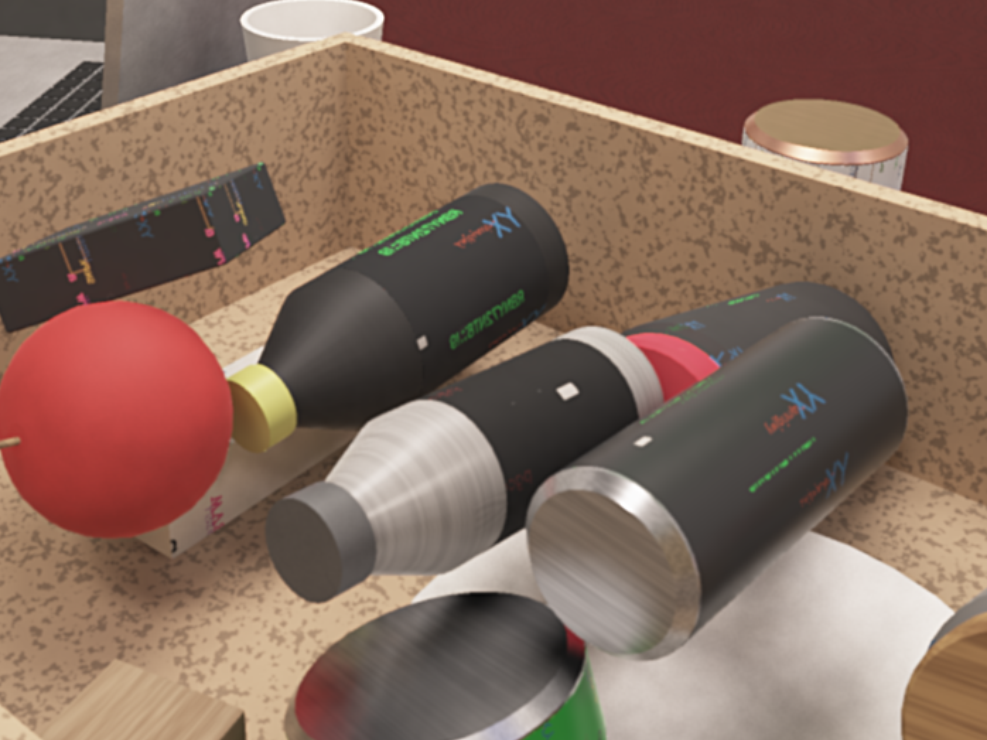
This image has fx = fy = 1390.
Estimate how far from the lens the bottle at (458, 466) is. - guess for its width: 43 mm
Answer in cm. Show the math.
True size ≈ 4.7 cm
Endpoints: (427, 395), (500, 542)
Apparent size = √((500 - 427)² + (542 - 395)²) = 164 px
Distance from the camera = focal length · true size / apparent size = 1390 · 4.7 / 164 = 39.8 cm
